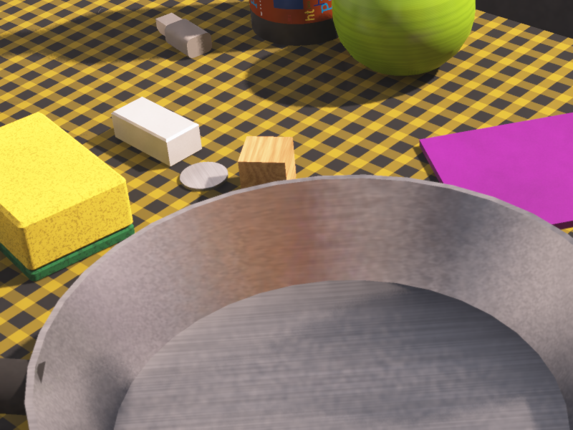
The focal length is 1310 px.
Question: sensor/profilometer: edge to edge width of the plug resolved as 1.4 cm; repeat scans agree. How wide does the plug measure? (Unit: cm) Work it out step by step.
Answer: True span ≈ 1.4 cm (from the question)
Answer: 1.4 cm
